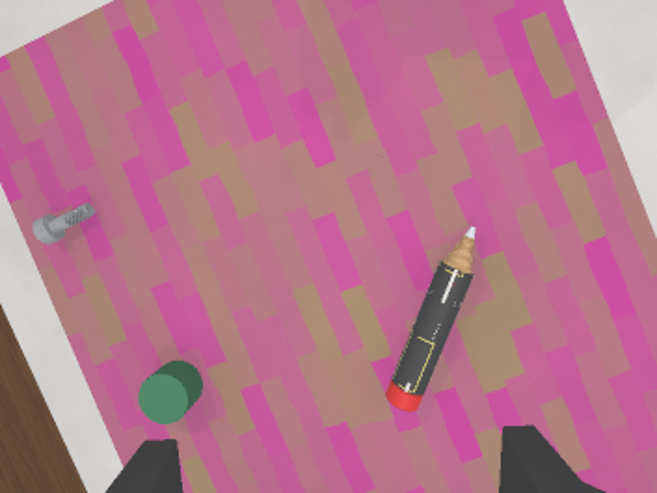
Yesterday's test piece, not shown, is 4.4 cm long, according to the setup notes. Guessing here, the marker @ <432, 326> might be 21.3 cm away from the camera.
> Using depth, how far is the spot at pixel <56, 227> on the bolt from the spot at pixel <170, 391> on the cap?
approx 10.9 cm
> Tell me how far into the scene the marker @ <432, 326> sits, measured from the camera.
23.6 cm, roughly.
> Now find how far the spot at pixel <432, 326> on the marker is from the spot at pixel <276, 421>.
Straight line: 10.6 cm.
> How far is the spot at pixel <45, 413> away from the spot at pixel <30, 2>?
Looks like 107.4 cm.
